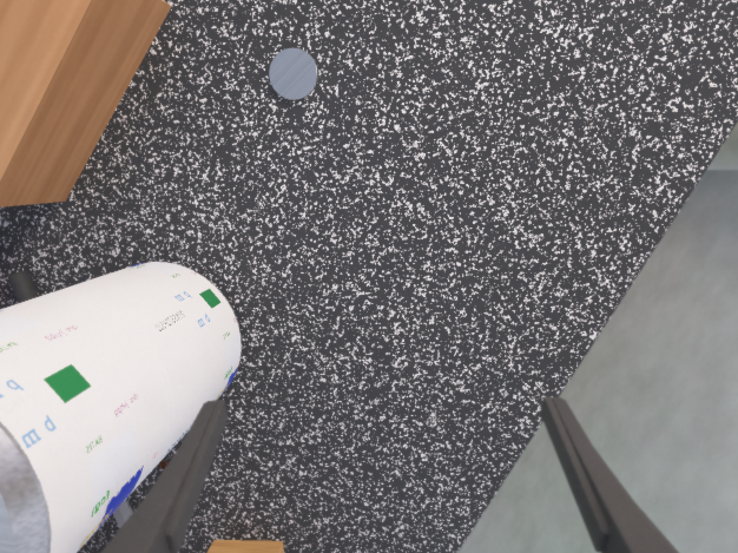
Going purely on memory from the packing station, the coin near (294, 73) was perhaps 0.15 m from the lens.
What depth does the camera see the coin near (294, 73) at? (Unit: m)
It's 0.2 m away.
